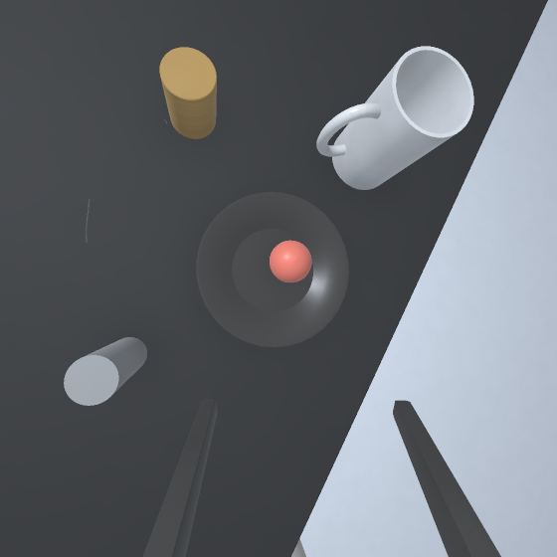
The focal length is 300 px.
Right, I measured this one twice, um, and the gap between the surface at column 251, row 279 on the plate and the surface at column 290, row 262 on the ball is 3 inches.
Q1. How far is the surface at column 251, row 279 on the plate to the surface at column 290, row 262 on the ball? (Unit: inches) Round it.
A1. 3 inches

